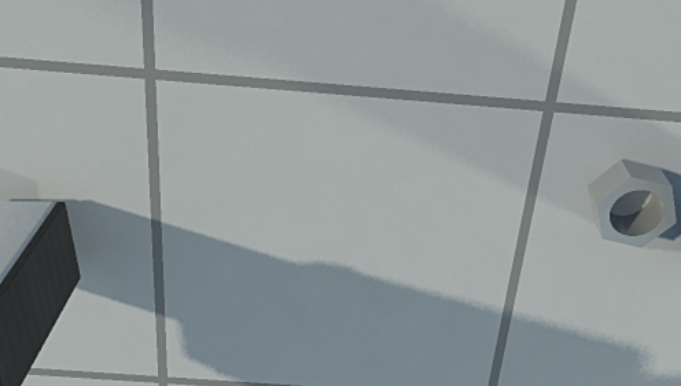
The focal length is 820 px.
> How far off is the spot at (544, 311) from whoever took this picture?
About 11.9 cm from the camera.
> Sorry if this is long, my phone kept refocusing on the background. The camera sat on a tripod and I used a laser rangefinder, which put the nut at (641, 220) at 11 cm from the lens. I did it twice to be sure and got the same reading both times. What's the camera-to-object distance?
The camera is 11 cm from the nut at (641, 220).
